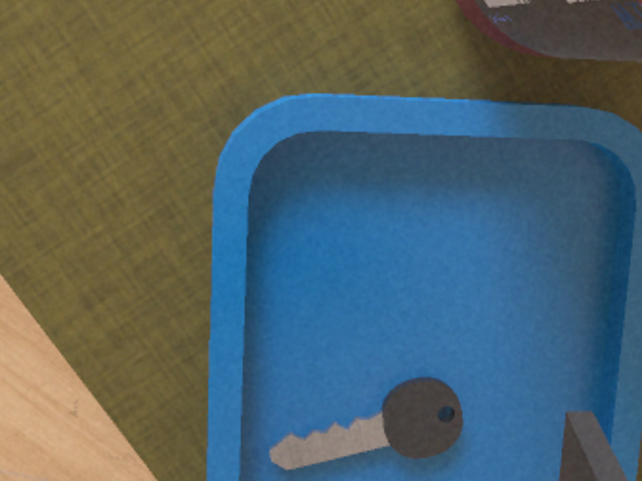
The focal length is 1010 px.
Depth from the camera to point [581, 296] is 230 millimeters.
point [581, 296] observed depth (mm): 230
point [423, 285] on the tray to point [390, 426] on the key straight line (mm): 33
